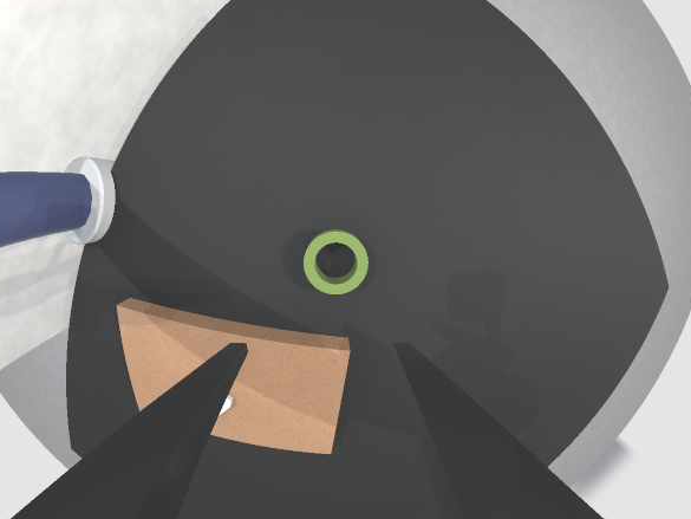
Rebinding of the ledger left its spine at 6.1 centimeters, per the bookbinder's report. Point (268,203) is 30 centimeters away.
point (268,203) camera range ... 30 centimeters.
